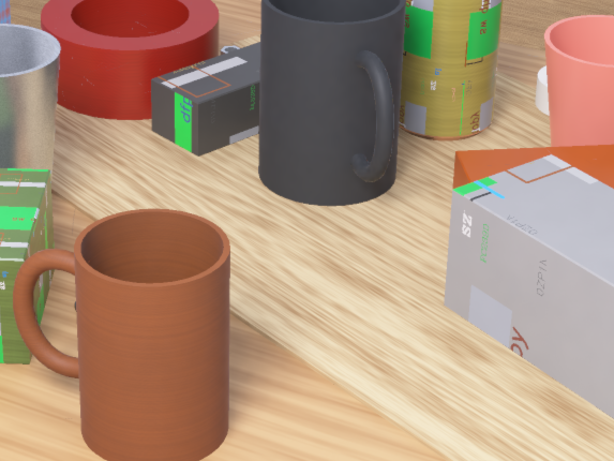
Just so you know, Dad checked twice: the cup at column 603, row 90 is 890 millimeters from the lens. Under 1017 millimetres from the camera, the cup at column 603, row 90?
Yes
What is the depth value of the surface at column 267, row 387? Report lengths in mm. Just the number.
761
